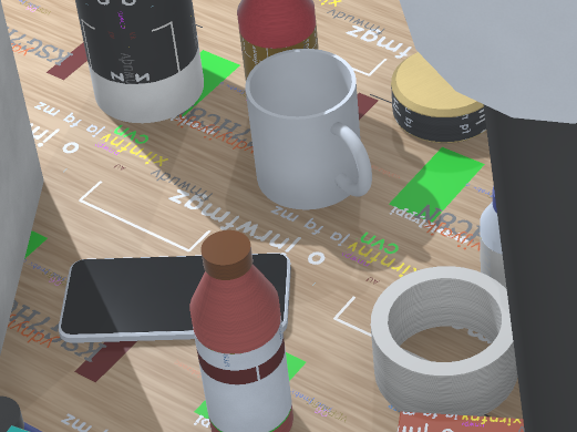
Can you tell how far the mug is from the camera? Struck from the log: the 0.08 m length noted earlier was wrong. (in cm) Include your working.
True size ≈ 11.9 cm
Edge pixels: (292, 50), (320, 207)
Size in the image = sqrt((320 - 292)^2 + (207 - 50)^2) = 159 px
Focal length ≈ 1790 px
Depth = focal length * true size / size in the image = 1790 * 11.9 / 159 = 134.0 cm
